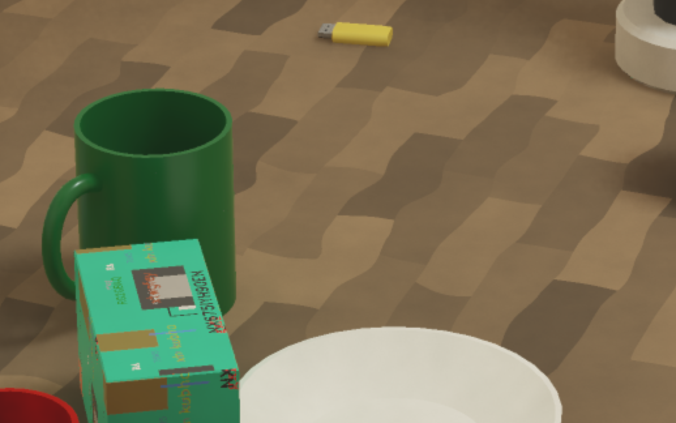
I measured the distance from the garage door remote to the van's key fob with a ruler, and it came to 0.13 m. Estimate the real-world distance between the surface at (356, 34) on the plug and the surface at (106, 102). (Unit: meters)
0.33
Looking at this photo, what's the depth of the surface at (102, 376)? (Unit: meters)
1.65
